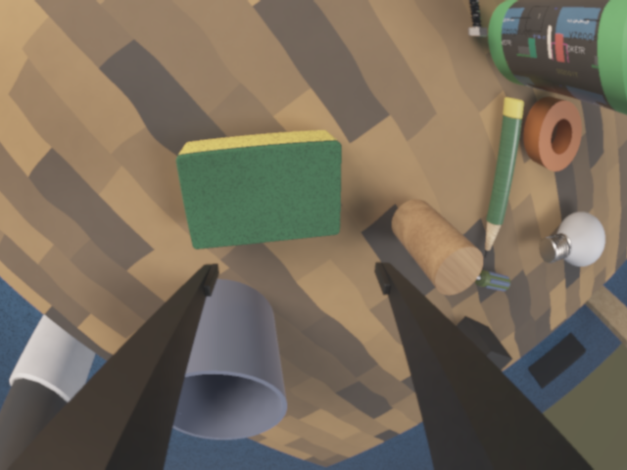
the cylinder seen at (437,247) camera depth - 19.6 cm
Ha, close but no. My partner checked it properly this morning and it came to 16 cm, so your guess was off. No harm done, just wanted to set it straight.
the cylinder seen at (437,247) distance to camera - 16 cm
